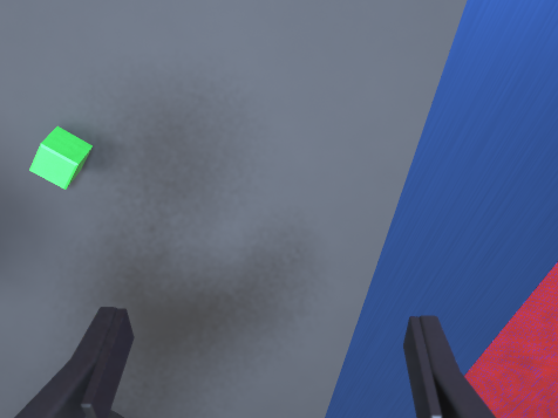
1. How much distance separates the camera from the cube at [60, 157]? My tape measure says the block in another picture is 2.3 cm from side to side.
27.3 cm.
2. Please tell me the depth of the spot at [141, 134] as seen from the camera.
28.4 cm.
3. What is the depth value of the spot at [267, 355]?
39.6 cm.
